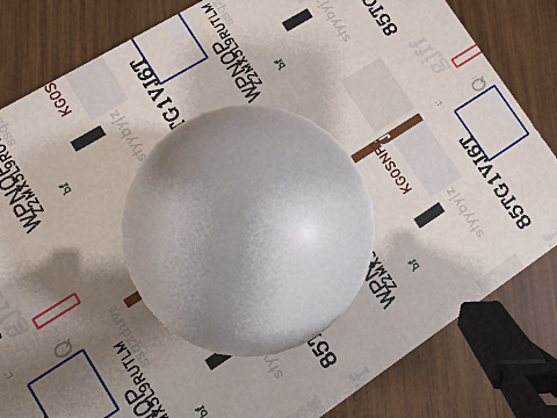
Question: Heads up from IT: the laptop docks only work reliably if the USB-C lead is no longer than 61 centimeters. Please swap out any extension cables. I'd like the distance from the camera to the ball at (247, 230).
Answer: Depth: 8 centimeters.

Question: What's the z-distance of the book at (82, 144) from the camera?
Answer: It's roughly 15 centimeters from the lens.

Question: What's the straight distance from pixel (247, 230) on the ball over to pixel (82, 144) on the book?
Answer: Approximately 10 centimeters.

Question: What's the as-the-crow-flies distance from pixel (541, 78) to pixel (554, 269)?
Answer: That's roughly 8 centimeters.

